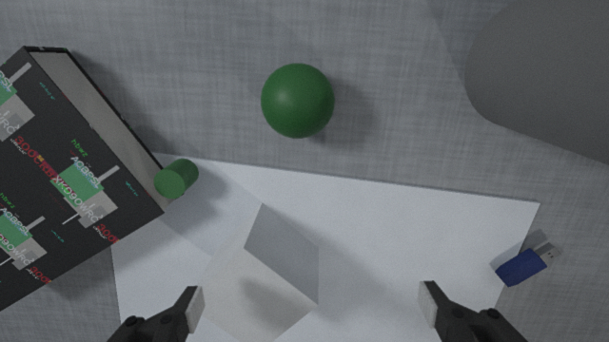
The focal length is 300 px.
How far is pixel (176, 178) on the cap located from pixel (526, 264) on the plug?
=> roughly 24.8 centimeters
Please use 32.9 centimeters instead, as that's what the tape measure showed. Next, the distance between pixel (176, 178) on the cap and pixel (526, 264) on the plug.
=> 32.9 centimeters
